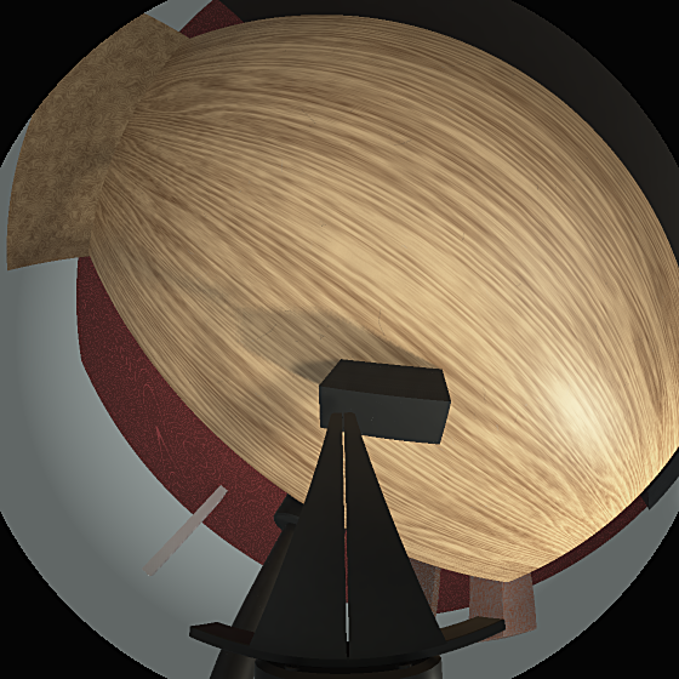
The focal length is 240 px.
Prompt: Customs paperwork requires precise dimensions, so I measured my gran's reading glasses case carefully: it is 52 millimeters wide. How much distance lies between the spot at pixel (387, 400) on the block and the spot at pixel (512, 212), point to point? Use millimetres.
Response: 172 millimeters

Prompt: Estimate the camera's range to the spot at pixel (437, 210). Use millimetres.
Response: 149 millimeters

